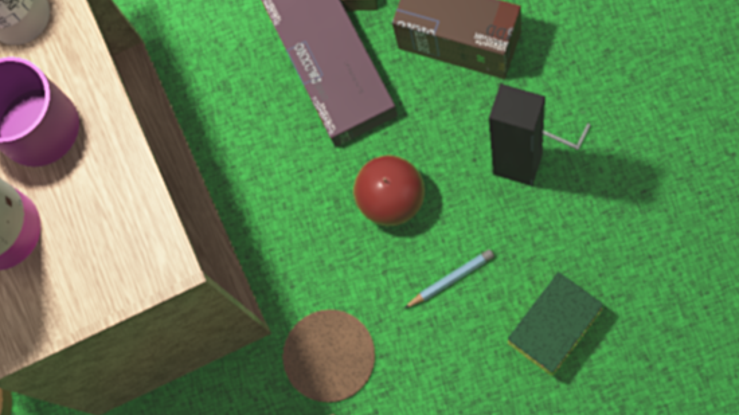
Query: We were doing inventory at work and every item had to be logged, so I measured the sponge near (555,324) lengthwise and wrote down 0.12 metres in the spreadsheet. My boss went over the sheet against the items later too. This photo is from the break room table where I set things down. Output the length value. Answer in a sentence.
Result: It's 0.12 metres, as stated.
